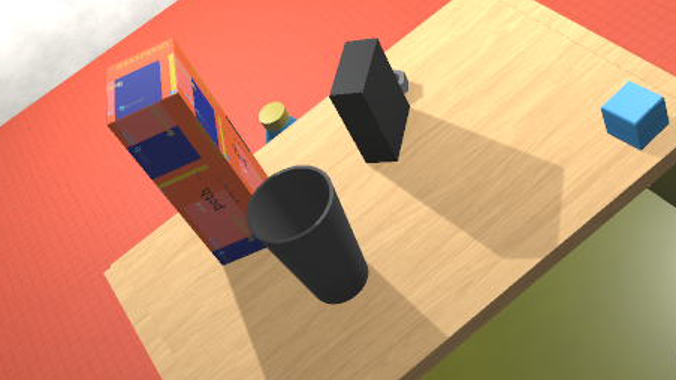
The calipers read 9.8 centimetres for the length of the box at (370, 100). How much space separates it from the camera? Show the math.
Real size = 9.8 cm (as stated)
Edge pixels: (344, 50), (397, 157)
Apparent size = sqrt((397 - 344)**2 + (157 - 50)**2) = 119 px
Focal length ~ 910 px
Distance from the camera = focal length * real size / apparent size = 910 * 9.8 / 119 = 74.9 cm
